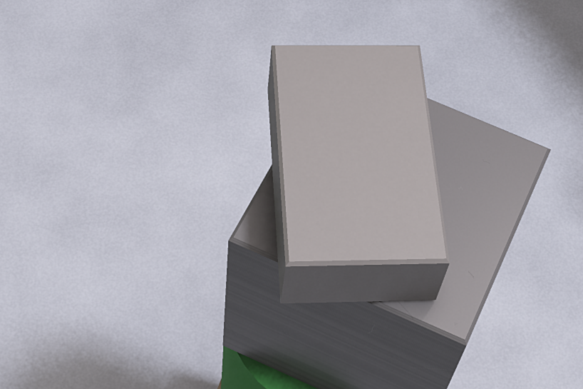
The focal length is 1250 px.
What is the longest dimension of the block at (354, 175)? Around 4.2 centimetres long.
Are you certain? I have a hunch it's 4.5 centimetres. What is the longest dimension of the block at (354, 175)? close to 4.2 centimetres
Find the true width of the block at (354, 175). Maybe 2.5 centimetres.
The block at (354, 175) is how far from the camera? Its depth is about 19 centimetres.
